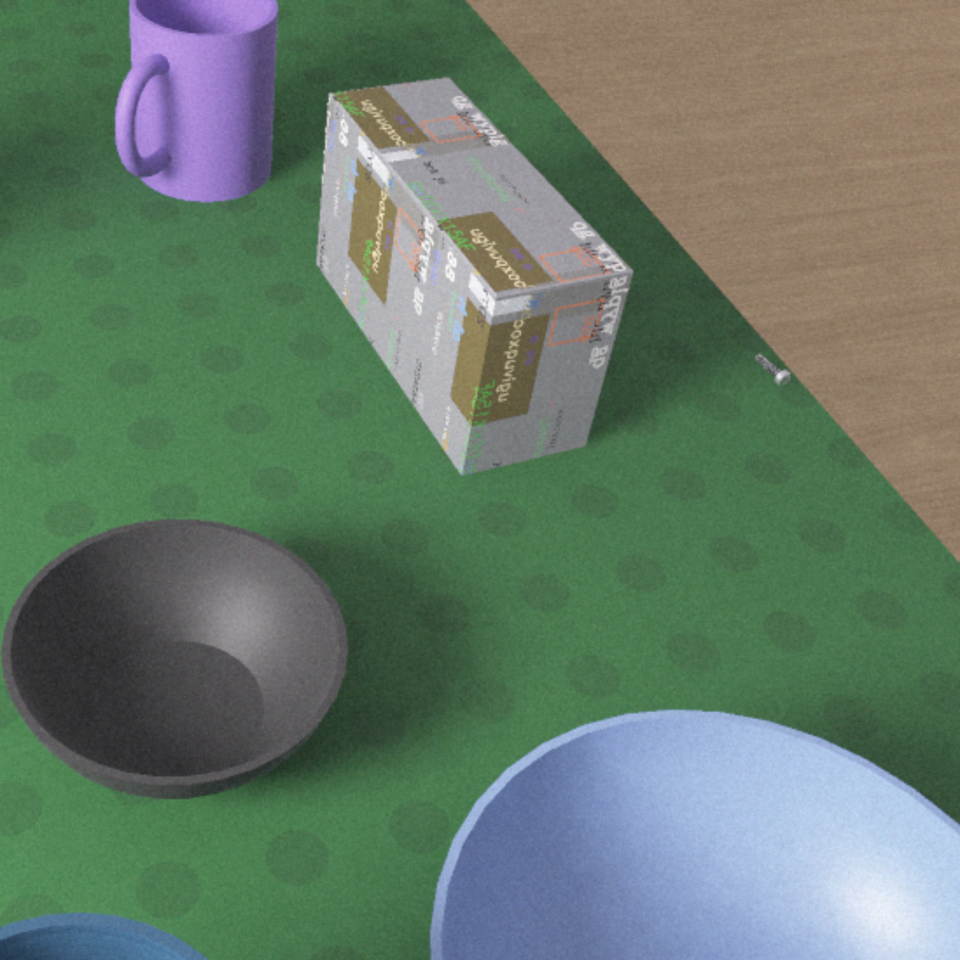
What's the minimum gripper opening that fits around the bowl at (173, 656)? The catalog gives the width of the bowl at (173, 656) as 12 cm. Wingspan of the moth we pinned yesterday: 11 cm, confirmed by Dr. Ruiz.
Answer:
12 cm
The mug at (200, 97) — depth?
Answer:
roughly 71 cm
